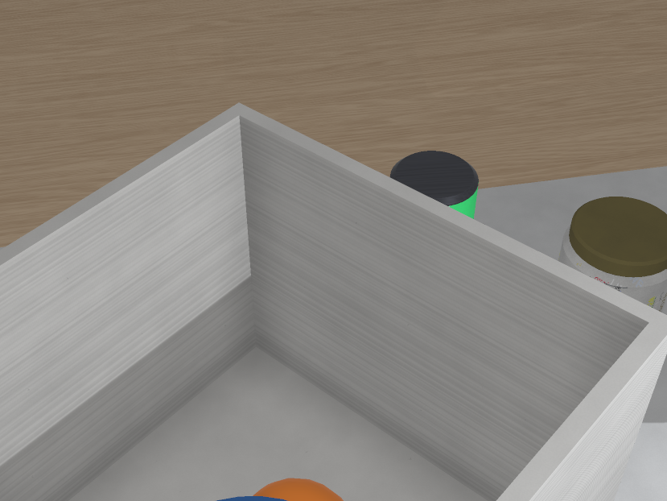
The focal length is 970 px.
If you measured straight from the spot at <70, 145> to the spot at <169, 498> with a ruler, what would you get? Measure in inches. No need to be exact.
I get 75 inches.

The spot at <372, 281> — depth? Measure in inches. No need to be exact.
Around 24 inches.

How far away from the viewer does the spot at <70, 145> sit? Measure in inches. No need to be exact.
96 inches, roughly.

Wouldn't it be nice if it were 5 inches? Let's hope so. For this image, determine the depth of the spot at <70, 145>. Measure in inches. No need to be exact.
The depth is 96 inches.

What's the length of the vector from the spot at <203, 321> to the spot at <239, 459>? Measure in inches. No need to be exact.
The distance is about 4 inches.

